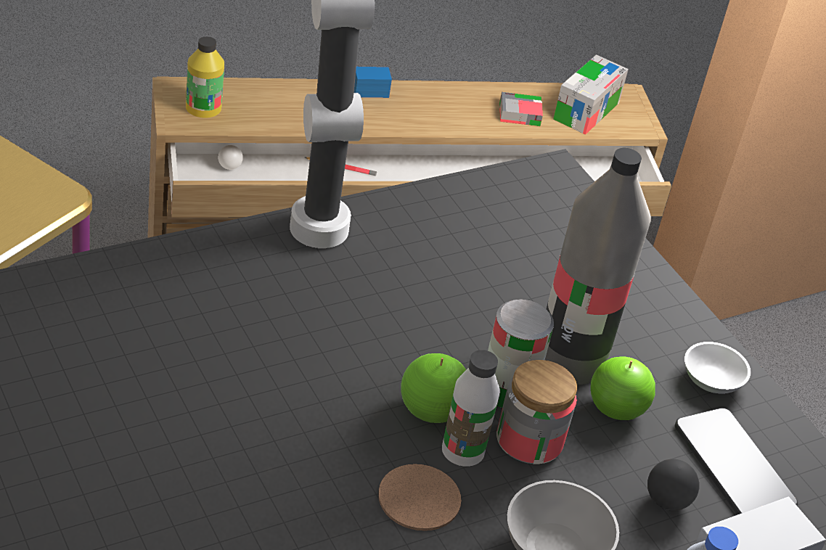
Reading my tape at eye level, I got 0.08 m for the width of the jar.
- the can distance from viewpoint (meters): 1.82
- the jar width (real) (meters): 0.08
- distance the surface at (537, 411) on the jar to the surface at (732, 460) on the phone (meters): 0.27
